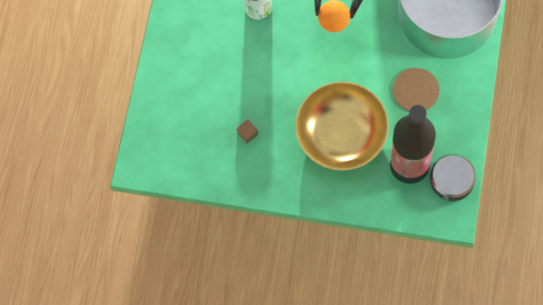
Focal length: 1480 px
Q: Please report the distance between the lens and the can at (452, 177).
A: Approximately 278 centimetres
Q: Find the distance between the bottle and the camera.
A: Approximately 262 centimetres
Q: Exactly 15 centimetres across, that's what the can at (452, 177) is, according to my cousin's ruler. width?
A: 15 centimetres
